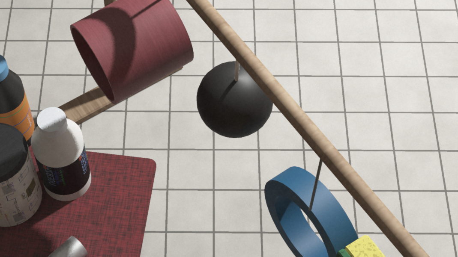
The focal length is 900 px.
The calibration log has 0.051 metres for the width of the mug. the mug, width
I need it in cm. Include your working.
Real size ≈ 5.1 cm (as stated)
There's nothing to calculate: the width is 5.1 cm.
